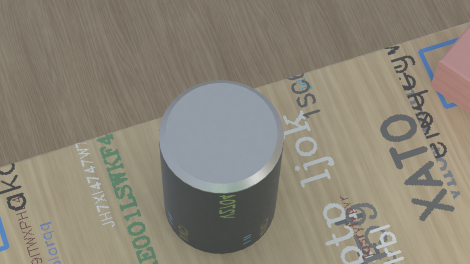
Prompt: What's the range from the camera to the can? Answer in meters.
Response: approx. 0.76 m

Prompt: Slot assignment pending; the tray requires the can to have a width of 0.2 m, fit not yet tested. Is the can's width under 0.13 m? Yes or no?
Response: yes

